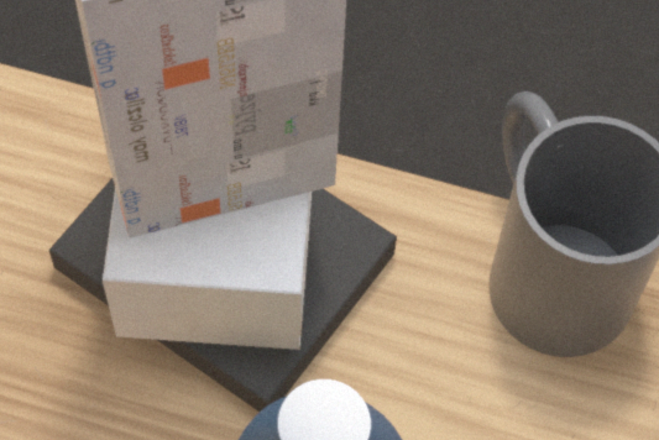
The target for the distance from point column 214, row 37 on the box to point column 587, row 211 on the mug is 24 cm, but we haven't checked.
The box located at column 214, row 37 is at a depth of 56.7 cm.
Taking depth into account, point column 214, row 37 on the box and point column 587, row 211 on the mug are 26.2 cm apart.
